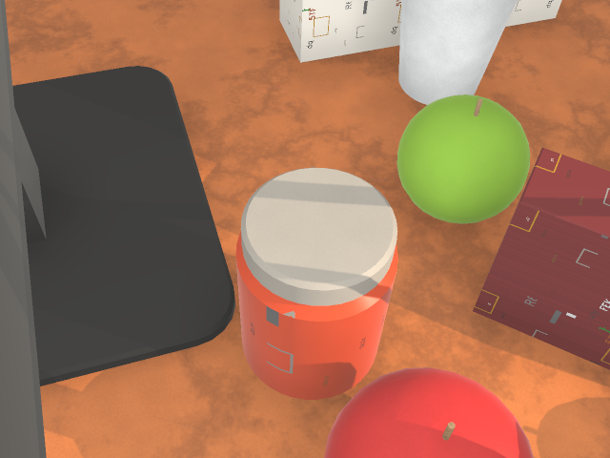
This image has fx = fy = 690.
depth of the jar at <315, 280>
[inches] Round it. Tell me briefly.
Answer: 10 in or so.
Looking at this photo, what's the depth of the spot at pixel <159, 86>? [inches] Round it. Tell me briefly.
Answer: About 18 in from the camera.
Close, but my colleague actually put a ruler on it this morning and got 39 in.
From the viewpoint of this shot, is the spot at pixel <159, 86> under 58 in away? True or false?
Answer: True.
